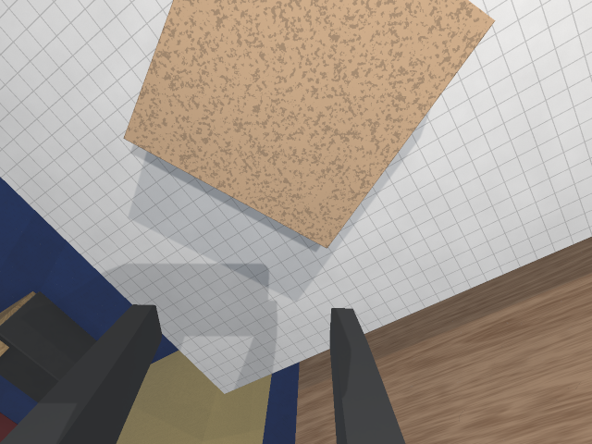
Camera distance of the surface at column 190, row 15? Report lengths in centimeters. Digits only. 25.4
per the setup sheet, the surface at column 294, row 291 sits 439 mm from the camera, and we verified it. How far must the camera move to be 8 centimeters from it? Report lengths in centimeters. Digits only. 35.9
